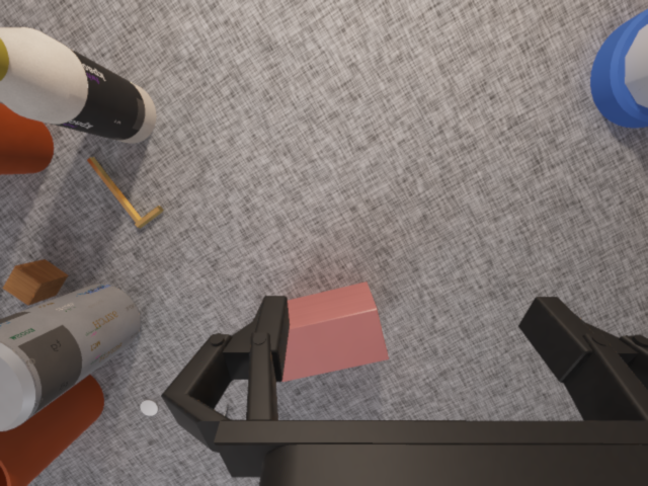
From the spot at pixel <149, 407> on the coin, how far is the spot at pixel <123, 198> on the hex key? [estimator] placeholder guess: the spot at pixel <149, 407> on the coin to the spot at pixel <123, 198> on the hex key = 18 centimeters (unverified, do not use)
Around 23 centimeters.

